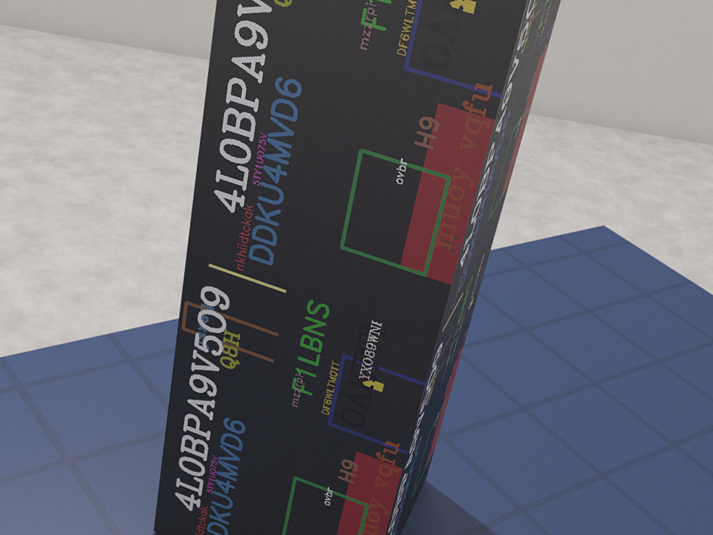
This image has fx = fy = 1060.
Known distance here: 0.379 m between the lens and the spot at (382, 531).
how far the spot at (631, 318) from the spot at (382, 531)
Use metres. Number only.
0.31
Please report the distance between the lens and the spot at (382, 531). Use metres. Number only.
0.379
